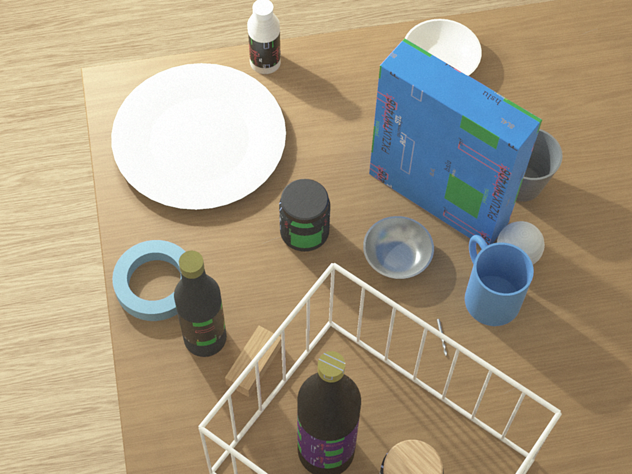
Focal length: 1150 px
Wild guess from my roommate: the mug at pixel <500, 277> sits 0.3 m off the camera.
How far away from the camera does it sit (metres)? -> 1.6 m
